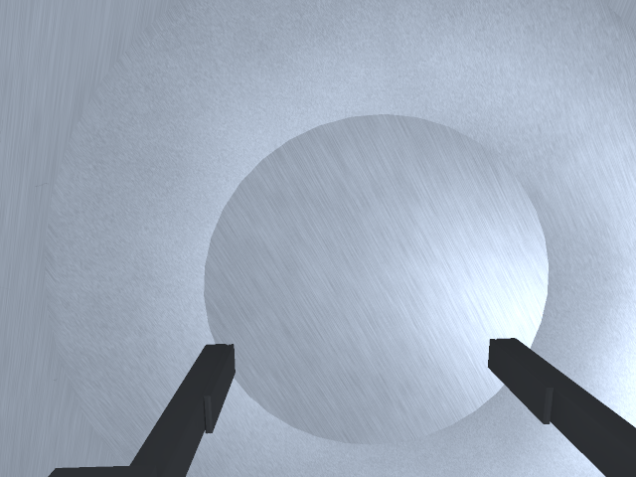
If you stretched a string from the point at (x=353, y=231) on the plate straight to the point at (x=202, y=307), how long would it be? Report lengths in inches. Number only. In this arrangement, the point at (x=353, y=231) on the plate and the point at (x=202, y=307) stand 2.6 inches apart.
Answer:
2.6
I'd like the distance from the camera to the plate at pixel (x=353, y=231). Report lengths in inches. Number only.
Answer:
5.3
